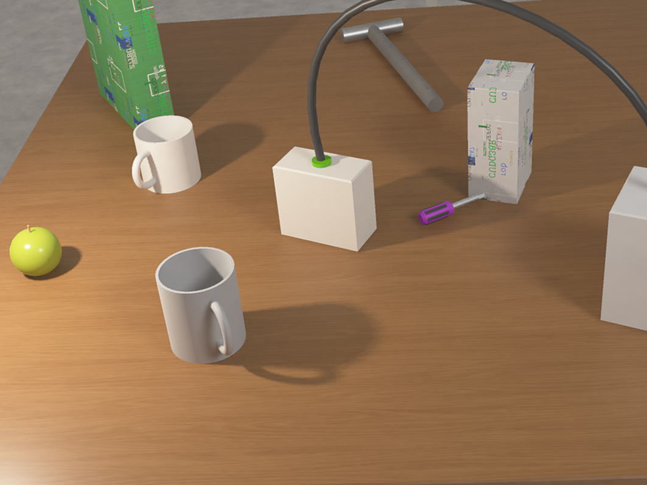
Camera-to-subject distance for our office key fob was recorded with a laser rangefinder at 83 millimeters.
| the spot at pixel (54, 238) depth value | 1290 millimeters |
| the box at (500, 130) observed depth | 1288 millimeters |
